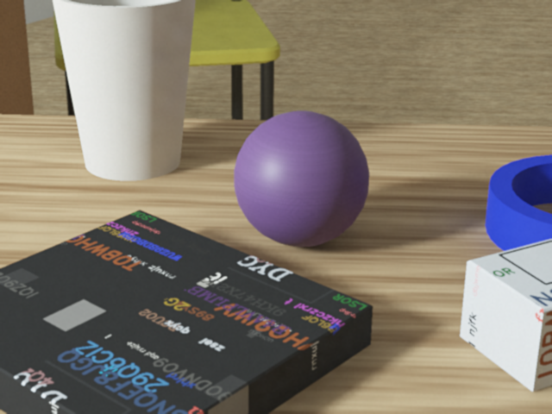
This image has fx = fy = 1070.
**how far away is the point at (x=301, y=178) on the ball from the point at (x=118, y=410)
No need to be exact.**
Looks like 16 cm.

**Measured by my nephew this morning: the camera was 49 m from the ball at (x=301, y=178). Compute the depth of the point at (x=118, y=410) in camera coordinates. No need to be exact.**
That's 37 cm.

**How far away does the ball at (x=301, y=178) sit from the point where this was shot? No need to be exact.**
Roughly 49 cm. The 49 m figure must have the wrong number or unit.

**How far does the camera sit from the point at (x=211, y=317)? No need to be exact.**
That's 43 cm.

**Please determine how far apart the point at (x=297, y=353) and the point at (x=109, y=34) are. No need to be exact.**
Looks like 23 cm.

